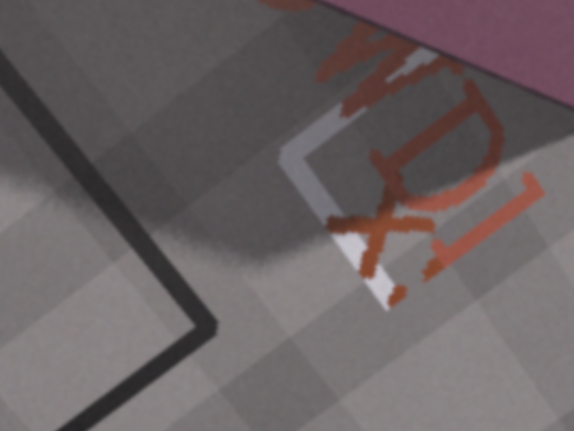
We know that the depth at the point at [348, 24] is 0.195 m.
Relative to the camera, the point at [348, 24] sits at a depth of 0.195 m.
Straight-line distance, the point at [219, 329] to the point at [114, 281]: 0.021 m.
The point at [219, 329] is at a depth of 0.204 m.
